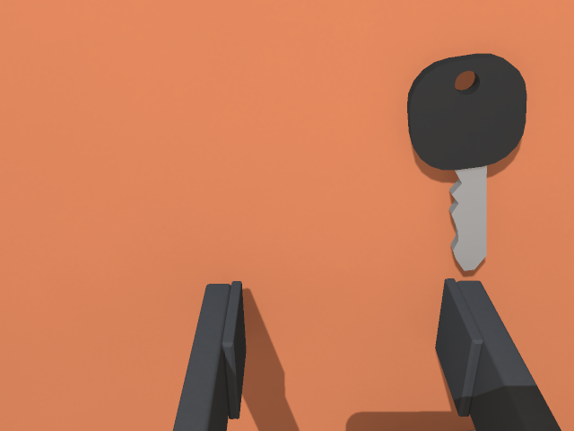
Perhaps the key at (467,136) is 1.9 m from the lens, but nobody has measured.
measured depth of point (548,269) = 0.11 m
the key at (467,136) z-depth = 0.094 m
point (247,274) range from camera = 0.114 m
